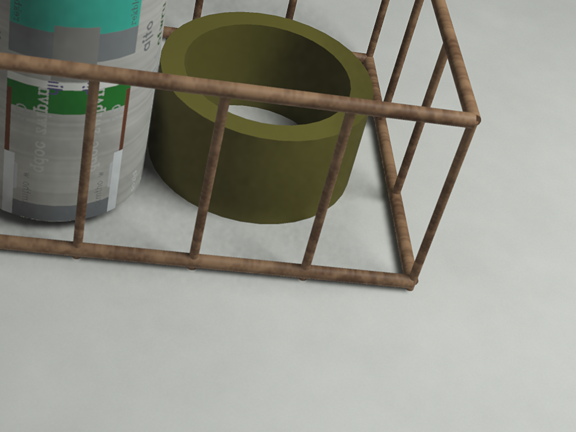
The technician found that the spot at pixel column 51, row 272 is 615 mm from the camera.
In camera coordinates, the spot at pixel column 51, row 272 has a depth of 615 mm.
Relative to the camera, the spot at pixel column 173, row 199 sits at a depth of 678 mm.
